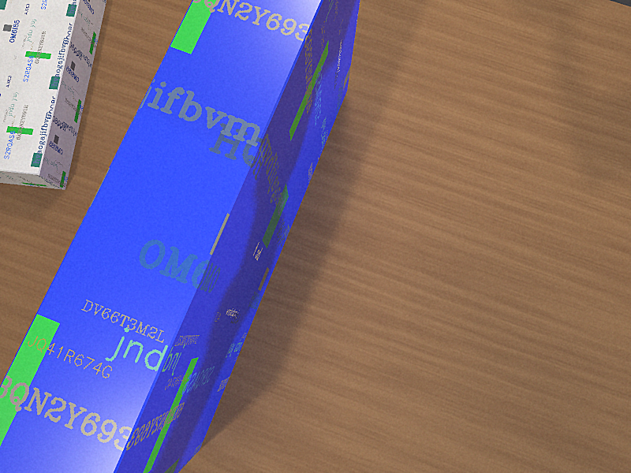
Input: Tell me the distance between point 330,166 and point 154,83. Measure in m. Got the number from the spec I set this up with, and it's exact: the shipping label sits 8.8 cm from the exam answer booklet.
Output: 0.216 m
